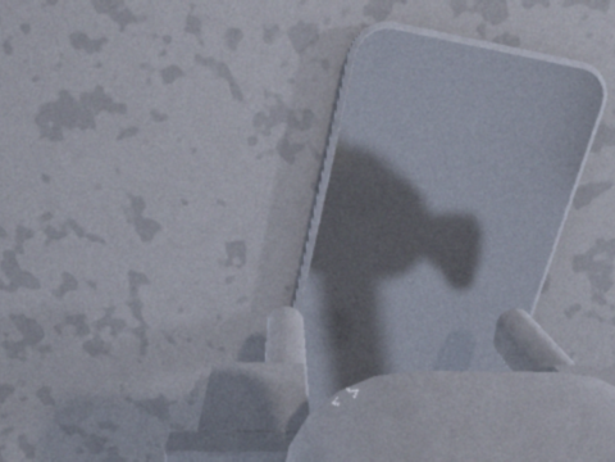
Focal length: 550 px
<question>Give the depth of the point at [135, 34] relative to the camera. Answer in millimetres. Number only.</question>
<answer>162</answer>
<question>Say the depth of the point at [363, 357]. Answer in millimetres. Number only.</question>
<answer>183</answer>
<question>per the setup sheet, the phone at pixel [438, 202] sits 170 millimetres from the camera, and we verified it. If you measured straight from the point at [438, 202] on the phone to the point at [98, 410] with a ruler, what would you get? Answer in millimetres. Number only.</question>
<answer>140</answer>
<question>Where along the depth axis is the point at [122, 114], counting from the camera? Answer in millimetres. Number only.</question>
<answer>169</answer>
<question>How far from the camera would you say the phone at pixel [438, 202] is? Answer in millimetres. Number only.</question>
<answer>170</answer>
